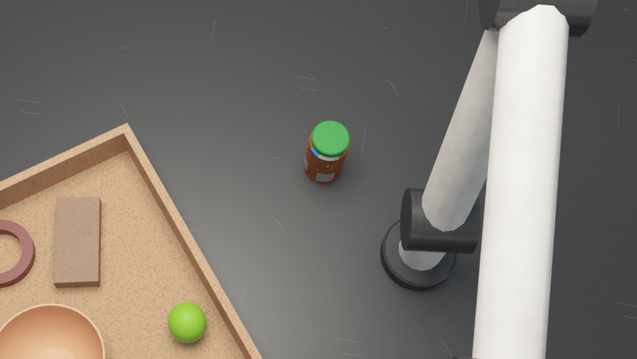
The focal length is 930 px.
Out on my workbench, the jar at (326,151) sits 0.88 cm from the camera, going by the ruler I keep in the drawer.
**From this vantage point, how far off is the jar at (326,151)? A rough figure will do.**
I think there's been a mix-up: it looks like 155 cm, not 0.88 cm.

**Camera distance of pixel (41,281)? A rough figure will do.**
154 cm

